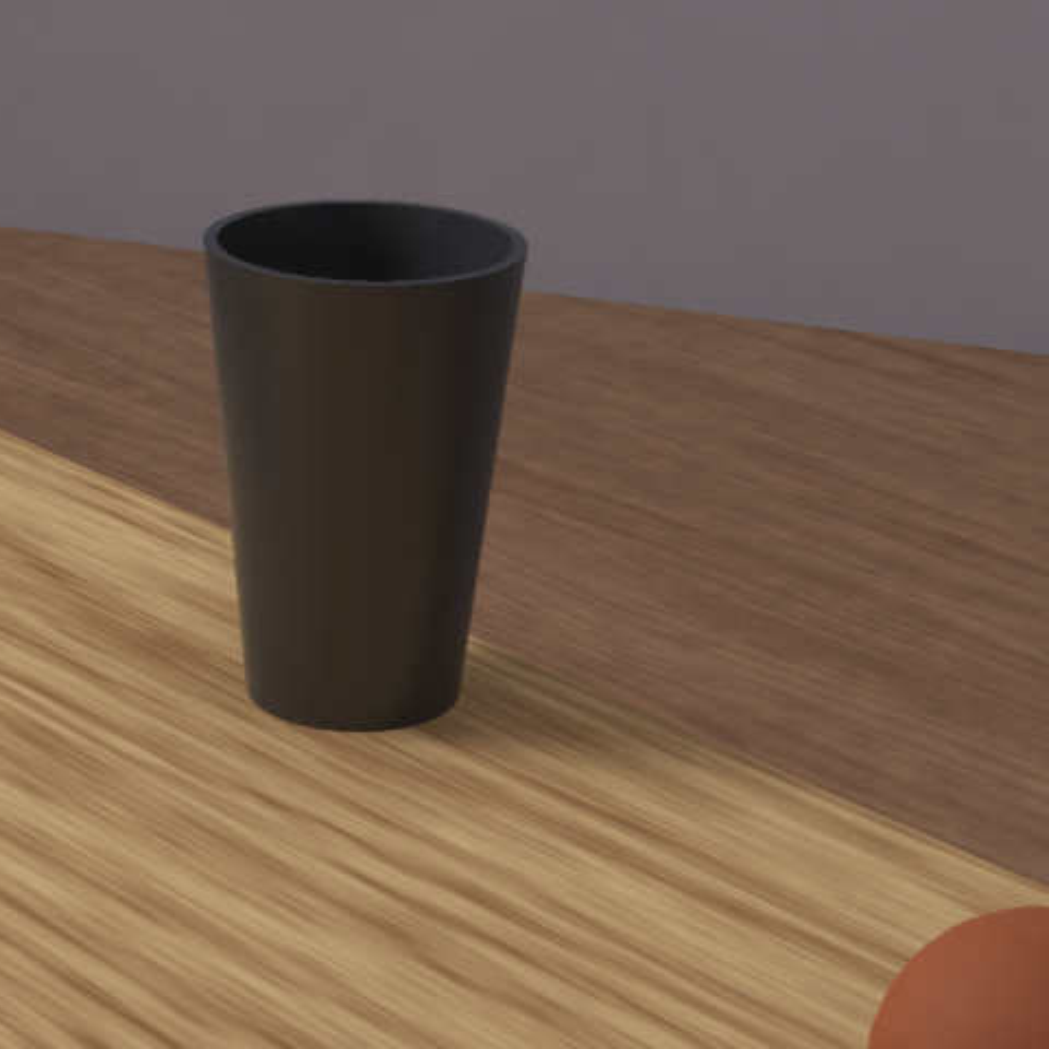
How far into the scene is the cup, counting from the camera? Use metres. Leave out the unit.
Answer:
0.617
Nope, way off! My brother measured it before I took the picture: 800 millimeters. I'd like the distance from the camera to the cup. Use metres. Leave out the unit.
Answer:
0.8
